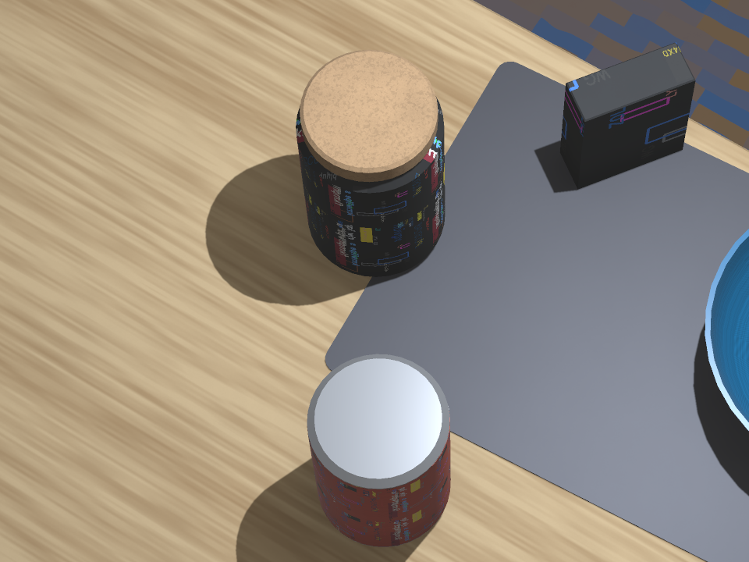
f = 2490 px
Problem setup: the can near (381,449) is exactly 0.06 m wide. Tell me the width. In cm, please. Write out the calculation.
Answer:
Actual size ~ 6.0 cm (given)
There's nothing to calculate: the width is 6.0 cm.
